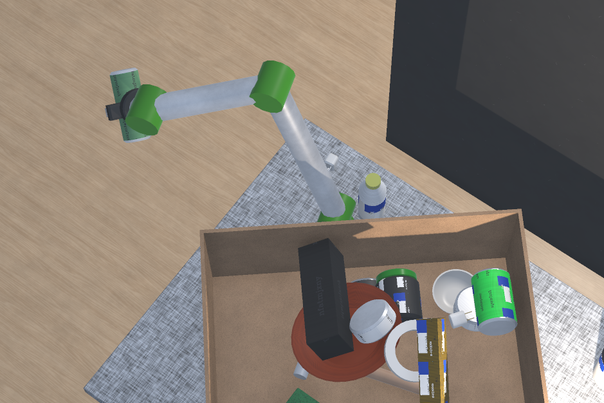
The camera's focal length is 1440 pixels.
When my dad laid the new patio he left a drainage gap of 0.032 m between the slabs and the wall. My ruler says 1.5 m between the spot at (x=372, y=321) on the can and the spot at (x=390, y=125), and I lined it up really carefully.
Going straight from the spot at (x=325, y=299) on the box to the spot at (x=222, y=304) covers 0.38 m.
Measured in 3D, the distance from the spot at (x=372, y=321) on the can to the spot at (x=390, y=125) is 1.5 m.
